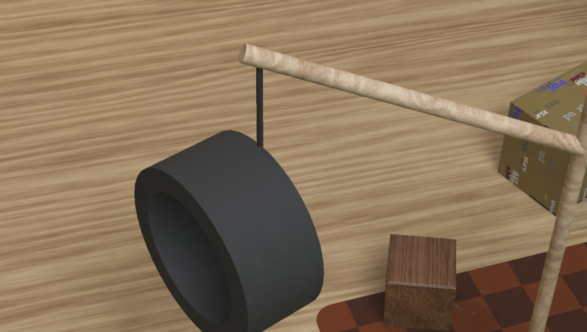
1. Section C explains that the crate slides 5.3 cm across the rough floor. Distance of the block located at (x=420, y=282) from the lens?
Approximately 80.1 cm
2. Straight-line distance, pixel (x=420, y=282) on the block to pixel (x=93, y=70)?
Approximately 41 cm
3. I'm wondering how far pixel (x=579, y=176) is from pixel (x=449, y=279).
Approximately 20.6 cm
